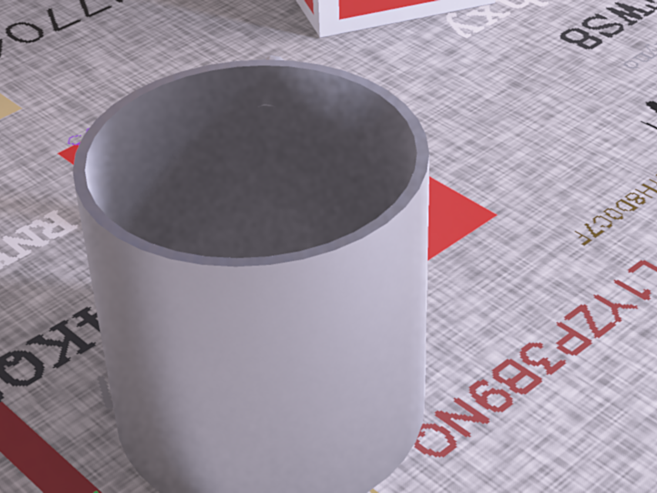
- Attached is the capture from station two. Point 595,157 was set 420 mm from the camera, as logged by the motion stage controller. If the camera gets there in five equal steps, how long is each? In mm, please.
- 84 mm
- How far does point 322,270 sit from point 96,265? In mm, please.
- 50 mm
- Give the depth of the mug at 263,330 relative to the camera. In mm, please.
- 281 mm
